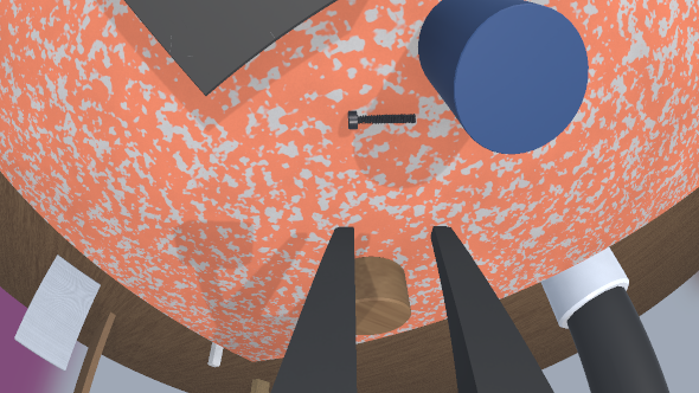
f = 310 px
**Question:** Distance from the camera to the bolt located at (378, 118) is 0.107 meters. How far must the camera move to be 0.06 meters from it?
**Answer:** 0.047 meters

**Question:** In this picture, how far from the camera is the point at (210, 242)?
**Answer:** 0.155 meters

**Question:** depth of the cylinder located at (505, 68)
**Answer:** 0.062 meters

